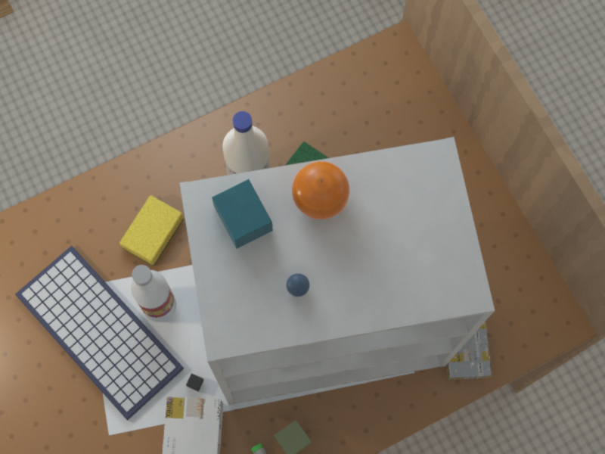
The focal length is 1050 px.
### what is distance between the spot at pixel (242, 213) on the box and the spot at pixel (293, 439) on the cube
about 1.8 ft

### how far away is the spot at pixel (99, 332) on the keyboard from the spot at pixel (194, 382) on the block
about 0.6 ft

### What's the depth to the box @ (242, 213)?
about 4.5 ft

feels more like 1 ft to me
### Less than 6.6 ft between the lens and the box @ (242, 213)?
yes

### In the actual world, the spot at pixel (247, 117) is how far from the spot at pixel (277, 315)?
about 1.3 ft

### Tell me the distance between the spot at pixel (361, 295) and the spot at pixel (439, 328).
about 0.6 ft

